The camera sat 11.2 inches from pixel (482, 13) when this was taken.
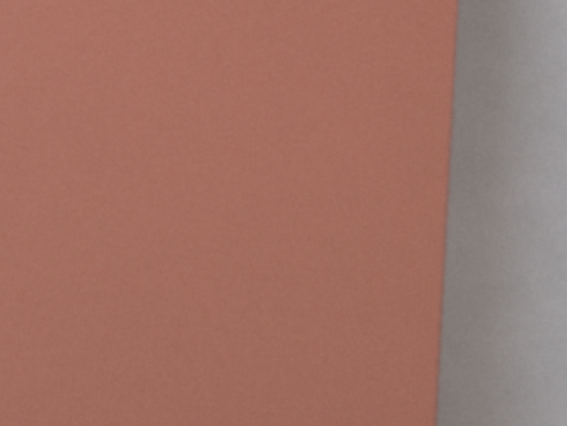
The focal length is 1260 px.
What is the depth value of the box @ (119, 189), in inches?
That's 8.3 inches.
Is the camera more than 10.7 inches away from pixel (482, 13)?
Yes
